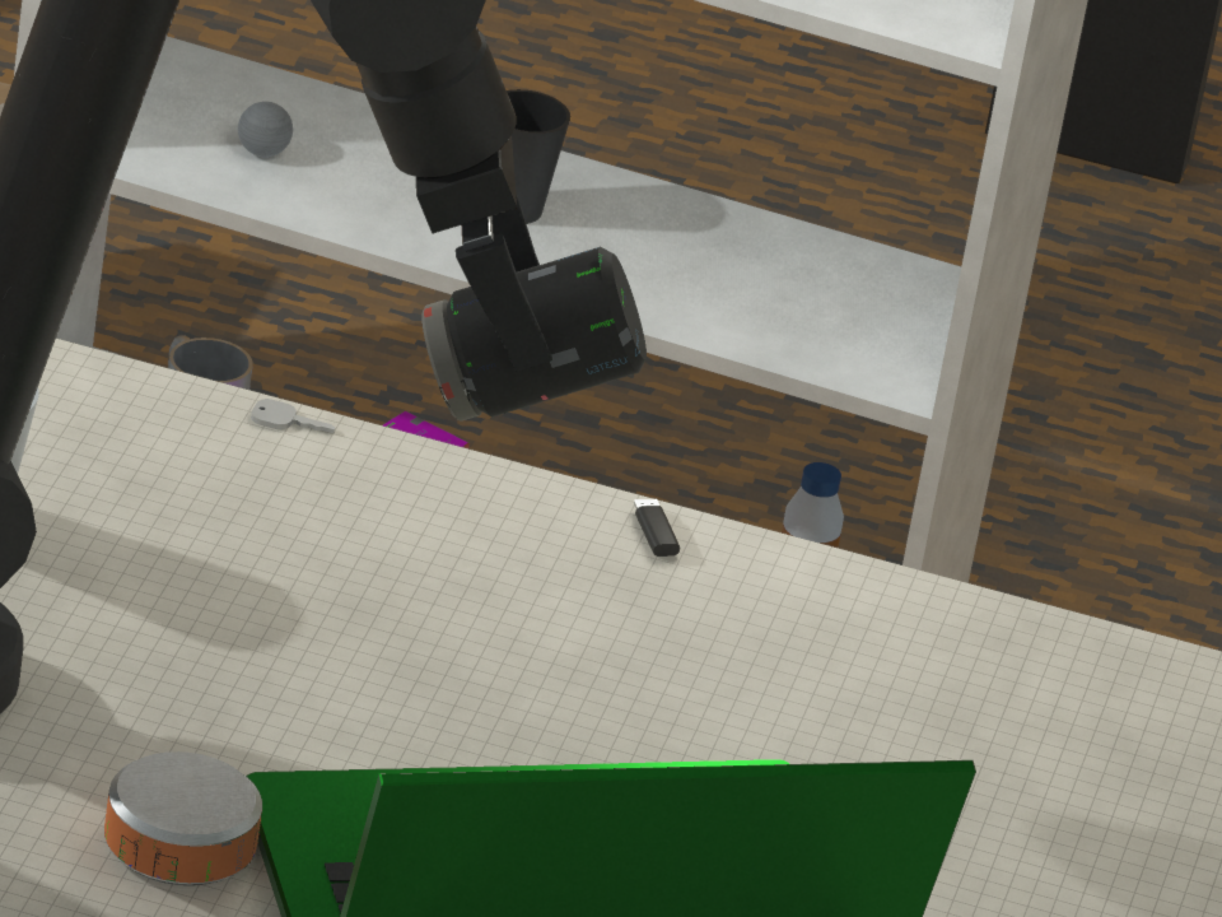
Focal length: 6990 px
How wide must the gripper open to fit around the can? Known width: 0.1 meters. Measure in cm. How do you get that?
Physical size = 10.0 cm (your figure)
No estimate is needed, so the answer is 10.0 cm.
